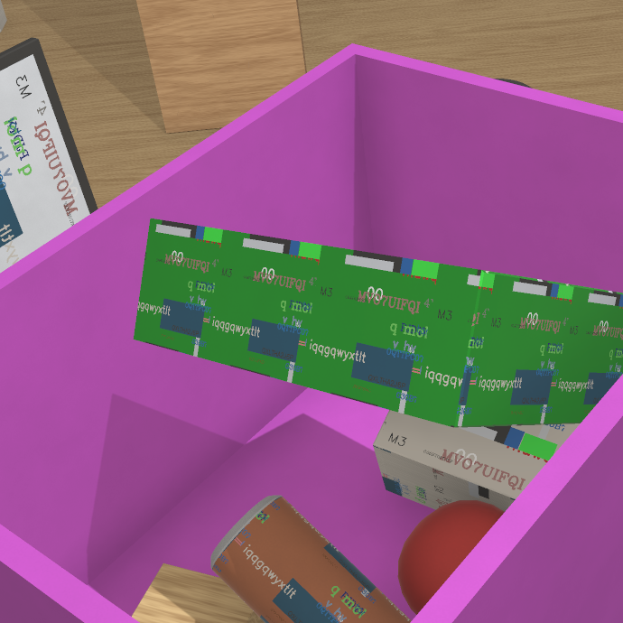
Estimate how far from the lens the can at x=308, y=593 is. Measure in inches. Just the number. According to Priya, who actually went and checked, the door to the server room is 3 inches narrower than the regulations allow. 21.1
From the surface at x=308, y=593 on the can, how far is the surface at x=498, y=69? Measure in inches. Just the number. 104.7
